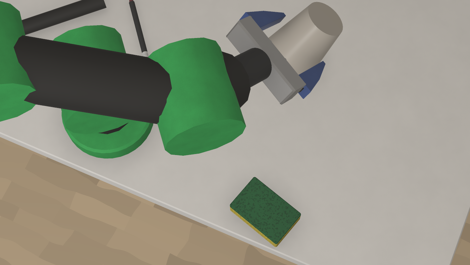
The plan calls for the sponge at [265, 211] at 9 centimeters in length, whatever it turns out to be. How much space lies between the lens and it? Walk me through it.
Physical size ~ 9.3 cm
Opposite edges: (241, 191), (289, 231)
Size in pixels = sqrt((289 - 241)**2 + (231 - 191)**2) = 62 px
Focal length ~ 810 px
Distance = focal length * physical size / size in pixels = 810 * 9.3 / 62 = 121.5 cm
